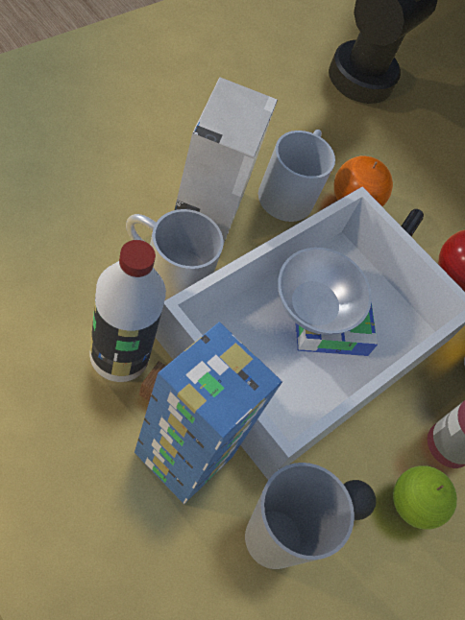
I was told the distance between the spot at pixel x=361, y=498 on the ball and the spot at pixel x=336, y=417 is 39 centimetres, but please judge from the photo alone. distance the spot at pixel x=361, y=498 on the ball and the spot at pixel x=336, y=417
I'd say 8.5 centimetres.
